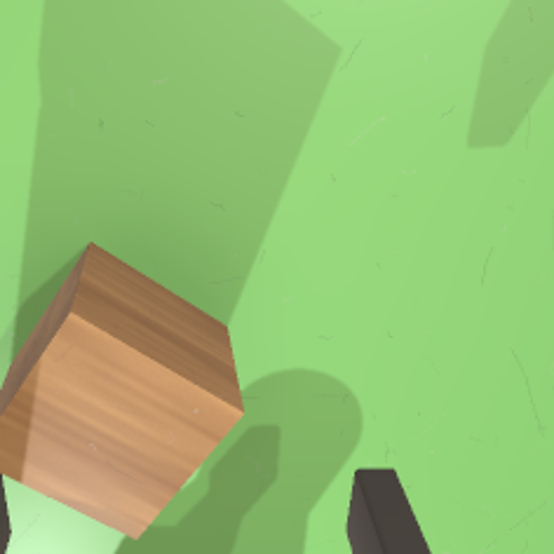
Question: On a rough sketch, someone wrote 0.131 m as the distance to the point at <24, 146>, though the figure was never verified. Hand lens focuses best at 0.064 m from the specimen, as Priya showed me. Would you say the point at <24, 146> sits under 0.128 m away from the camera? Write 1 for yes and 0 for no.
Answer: 0

